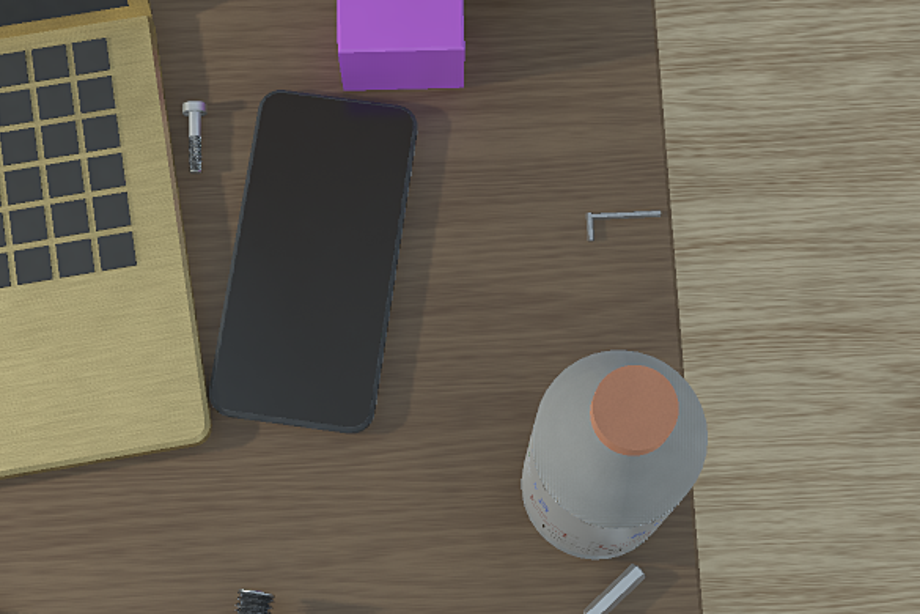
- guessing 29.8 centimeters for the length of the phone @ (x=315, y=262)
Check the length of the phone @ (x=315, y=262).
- About 15.4 centimeters, I think.
